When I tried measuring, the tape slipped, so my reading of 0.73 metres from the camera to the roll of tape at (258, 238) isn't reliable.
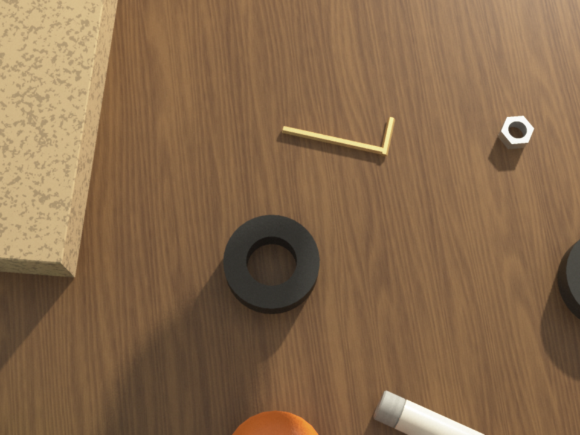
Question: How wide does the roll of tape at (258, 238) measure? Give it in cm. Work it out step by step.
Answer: Depth ≈ 55.8 cm
Endpoints: (223, 264), (319, 264)
Span in the image = 319 − 223 = 96 px
Focal length ≈ 890 px
True span = depth × span in the image ÷ focal length = 55.8 × 96 ÷ 890 = 6.0 cm
